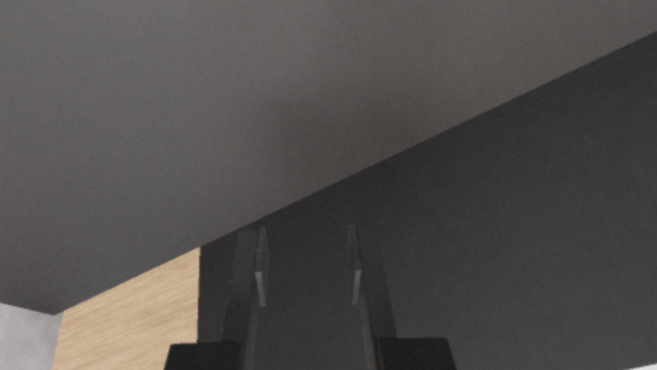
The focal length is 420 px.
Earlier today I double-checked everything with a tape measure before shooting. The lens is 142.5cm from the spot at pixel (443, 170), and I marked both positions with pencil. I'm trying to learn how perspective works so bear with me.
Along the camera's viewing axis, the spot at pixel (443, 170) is 142.5cm out.
